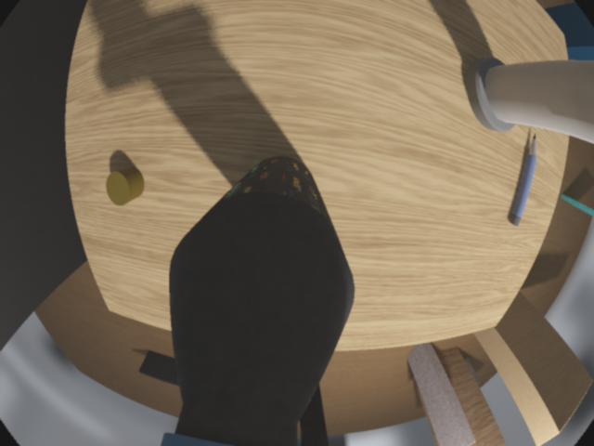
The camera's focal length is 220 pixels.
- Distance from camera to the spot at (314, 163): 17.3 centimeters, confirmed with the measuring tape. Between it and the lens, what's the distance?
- 17.3 centimeters
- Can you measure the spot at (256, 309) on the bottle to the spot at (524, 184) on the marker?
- 32.1 centimeters
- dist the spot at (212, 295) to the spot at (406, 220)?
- 19.7 centimeters
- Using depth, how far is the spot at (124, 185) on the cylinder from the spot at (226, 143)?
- 10 centimeters
